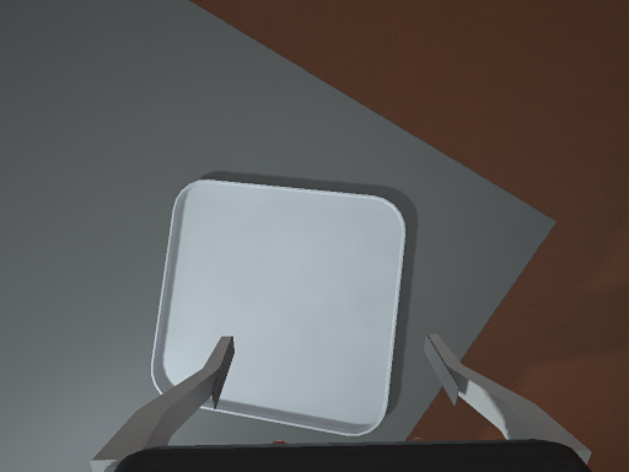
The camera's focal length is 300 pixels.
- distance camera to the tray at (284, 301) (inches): 12.7
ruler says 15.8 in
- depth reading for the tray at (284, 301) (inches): 15.8
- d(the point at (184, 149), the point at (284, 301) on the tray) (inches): 10.4
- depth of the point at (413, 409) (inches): 14.9
